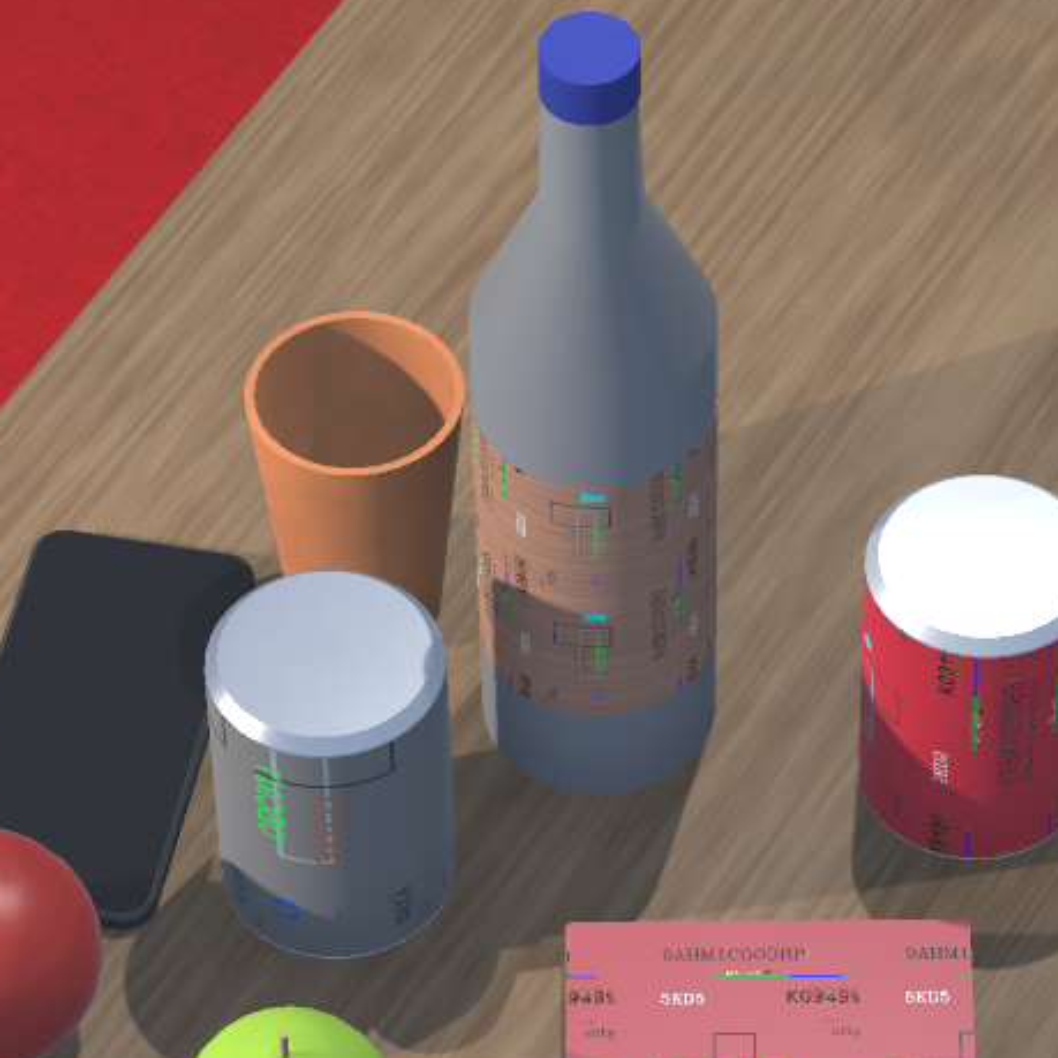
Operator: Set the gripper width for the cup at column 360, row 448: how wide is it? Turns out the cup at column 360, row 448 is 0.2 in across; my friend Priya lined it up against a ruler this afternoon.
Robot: 0.2 in can't be right. It looks like about 0.2 feet.
